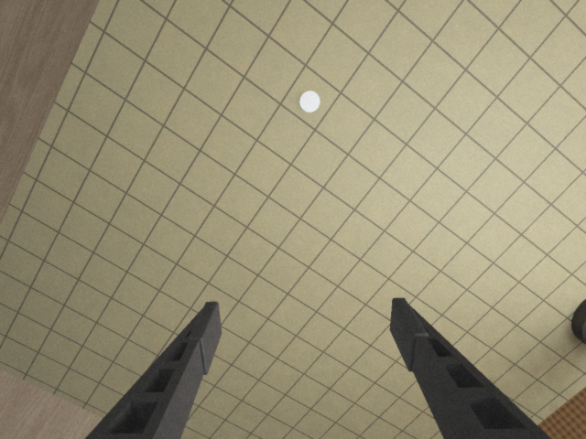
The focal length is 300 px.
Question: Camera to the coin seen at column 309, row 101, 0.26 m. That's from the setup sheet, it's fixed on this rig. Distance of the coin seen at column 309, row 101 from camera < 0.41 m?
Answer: Yes.

